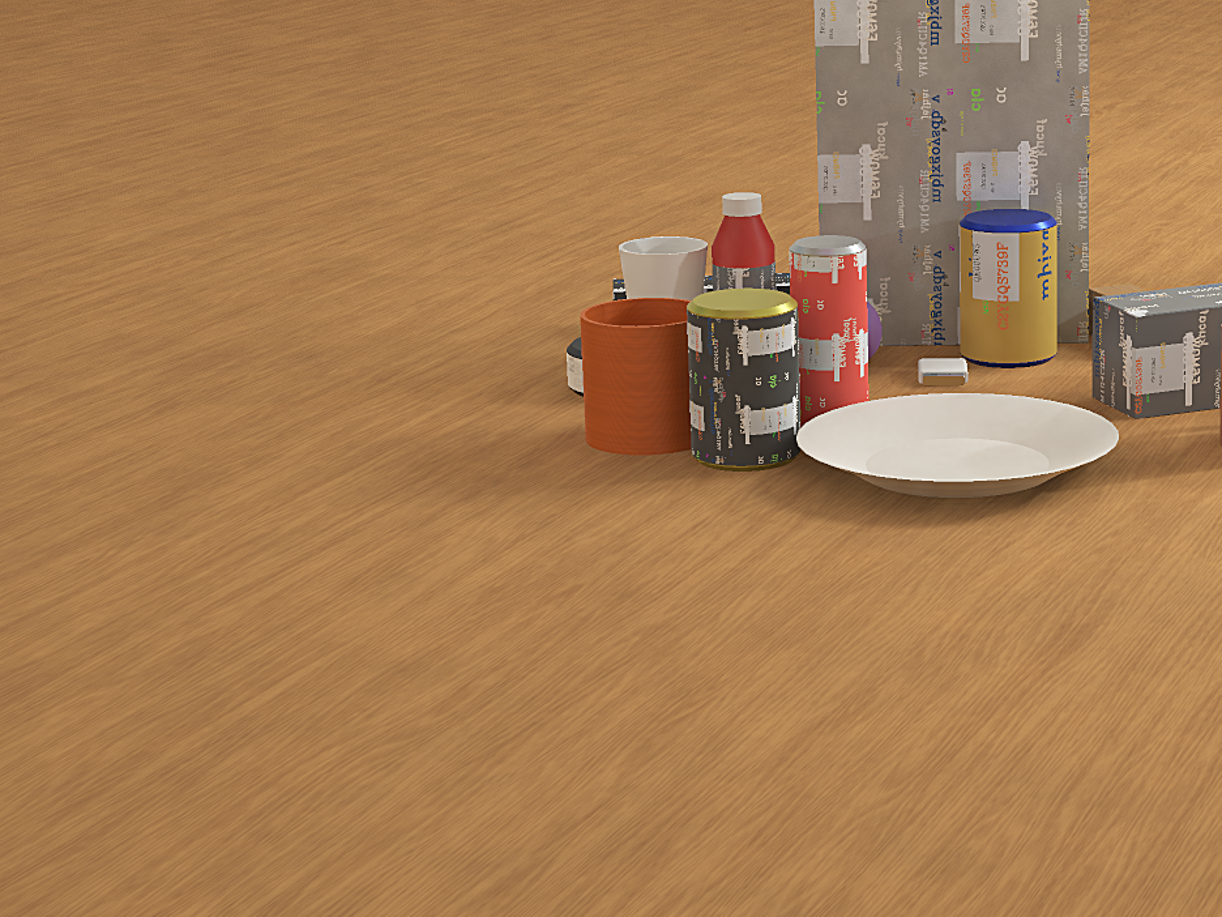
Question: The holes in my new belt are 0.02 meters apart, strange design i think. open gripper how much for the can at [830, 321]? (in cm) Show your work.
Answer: Depth ≈ 186.4 cm
Edges: (799, 332), (867, 329)
Size in the image = √((867 - 799)² + (332 - 329)²) = 68 px
Focal length ≈ 2710 px
Physical size = depth × size in the image / focal length = 186.4 × 68 / 2710 = 4.7 cm
